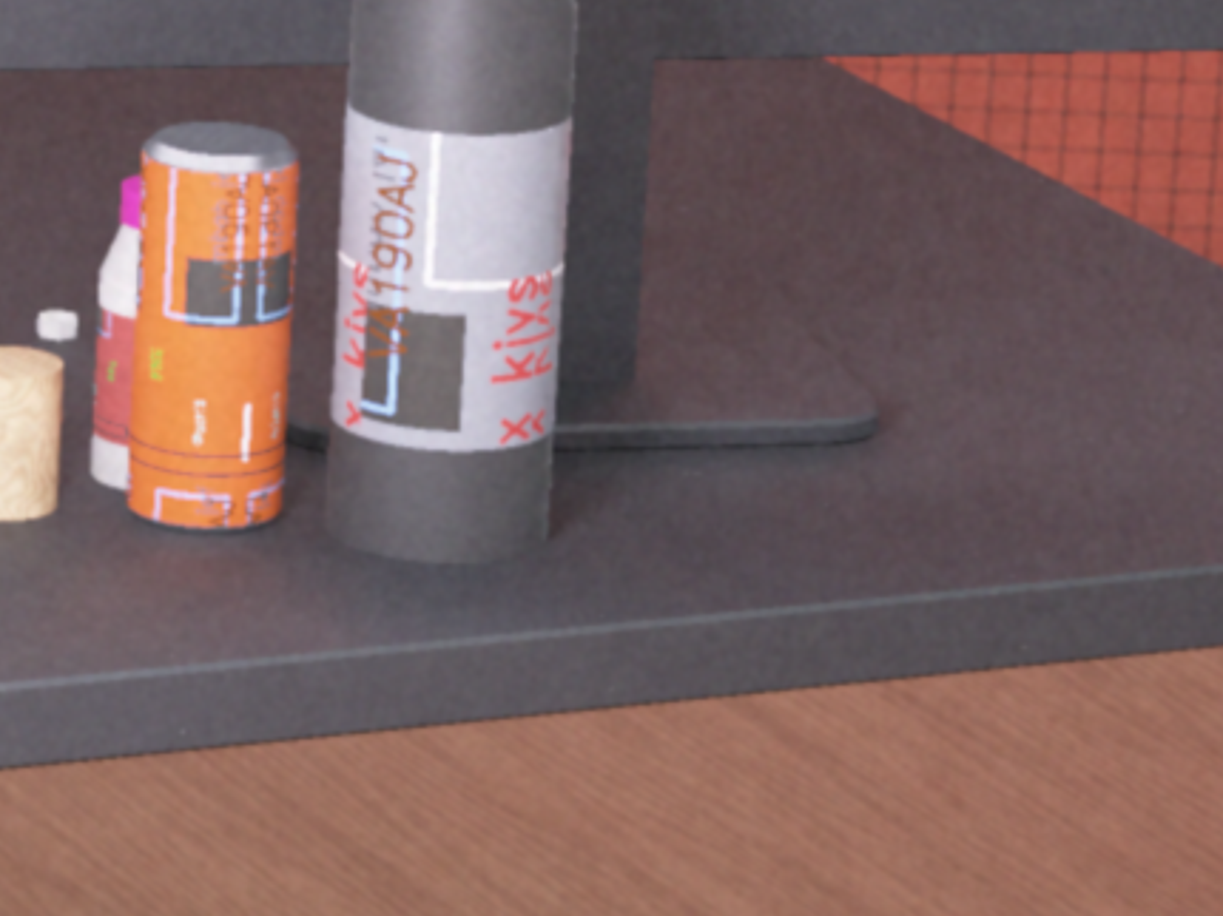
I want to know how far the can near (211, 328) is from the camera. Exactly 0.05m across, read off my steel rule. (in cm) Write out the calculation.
Real size ≈ 5.0 cm (your figure)
Endpoints: (134, 325), (287, 333)
Size in pixels = √((287 − 134)² + (333 − 325)²) = 153 px
Focal length ≈ 9970 px
Distance = focal length × real size / size in pixels = 9970 × 5.0 / 153 = 325.8 cm
